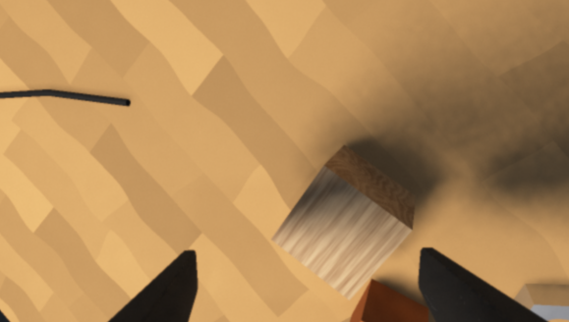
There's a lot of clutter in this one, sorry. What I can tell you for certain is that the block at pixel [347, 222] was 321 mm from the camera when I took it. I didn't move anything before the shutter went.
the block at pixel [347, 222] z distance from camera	321 mm
